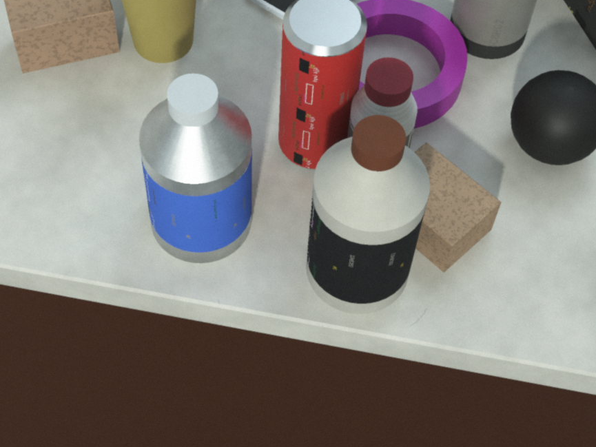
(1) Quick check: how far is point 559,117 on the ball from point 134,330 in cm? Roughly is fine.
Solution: 110 cm
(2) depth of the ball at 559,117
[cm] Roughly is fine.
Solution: 76 cm
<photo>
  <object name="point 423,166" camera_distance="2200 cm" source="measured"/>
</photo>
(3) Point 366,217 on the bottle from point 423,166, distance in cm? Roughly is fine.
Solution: 5 cm
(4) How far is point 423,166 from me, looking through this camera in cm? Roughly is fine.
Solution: 2200 cm can't be right. It looks like about 67 cm.
